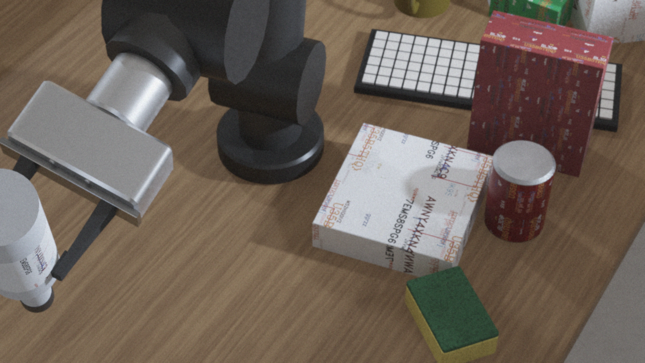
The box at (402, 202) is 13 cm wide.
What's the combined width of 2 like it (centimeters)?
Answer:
26 cm
